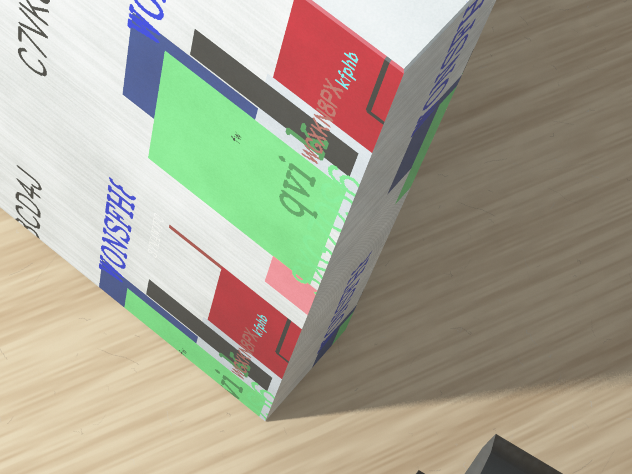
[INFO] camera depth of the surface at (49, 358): 69 cm
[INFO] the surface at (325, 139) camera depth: 50 cm
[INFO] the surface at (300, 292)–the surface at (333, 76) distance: 13 cm
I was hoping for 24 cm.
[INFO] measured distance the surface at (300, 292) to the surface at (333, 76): 13 cm
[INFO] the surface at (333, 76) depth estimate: 48 cm
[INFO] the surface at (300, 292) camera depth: 59 cm
